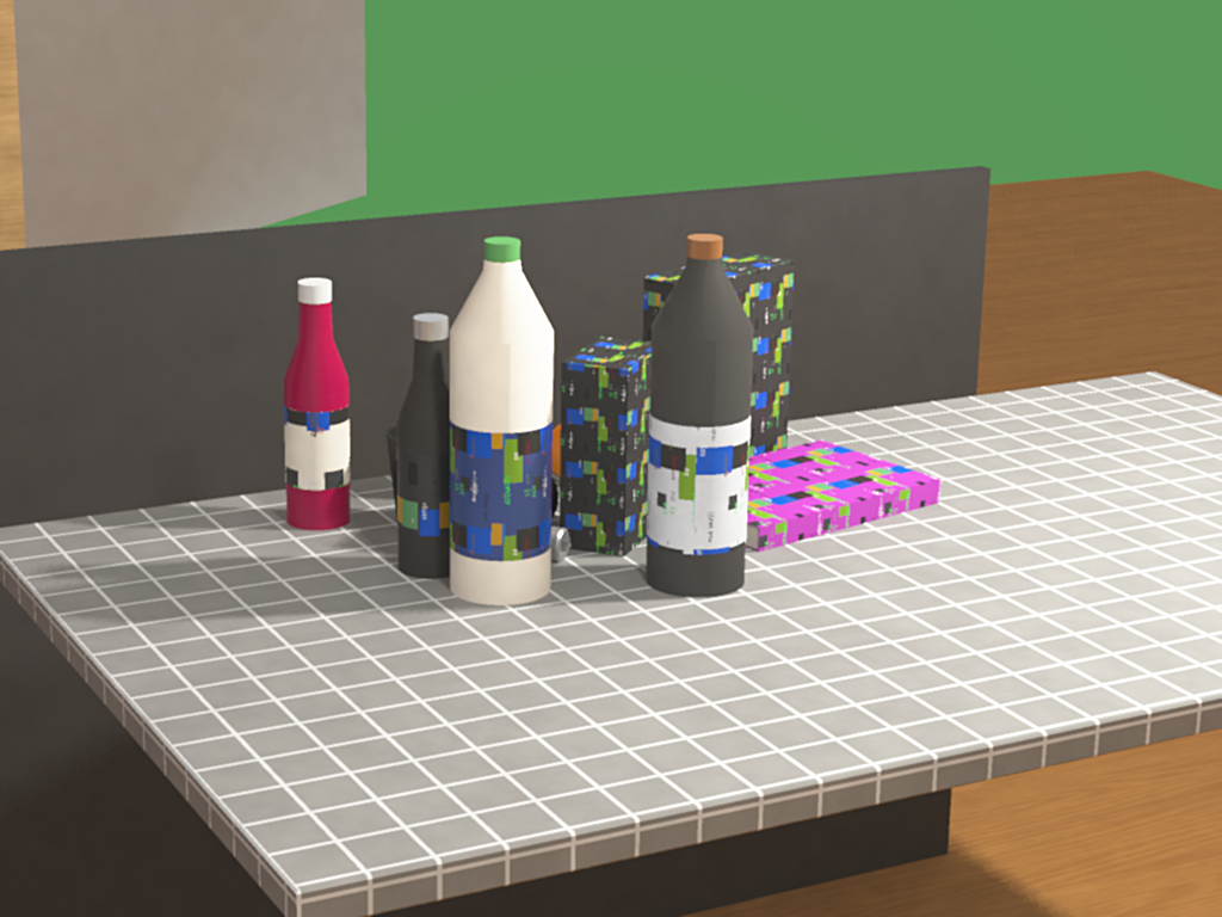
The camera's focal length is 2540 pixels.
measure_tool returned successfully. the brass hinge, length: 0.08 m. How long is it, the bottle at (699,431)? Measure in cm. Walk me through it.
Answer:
Depth ≈ 218.1 cm
Endpoints: (695, 597), (704, 234)
Size in pixels = √((704 − 695)² + (597 − 234)²) = 363 px
Real size = depth × size in pixels ÷ focal length = 218.1 × 363 ÷ 2540 = 31.2 cm
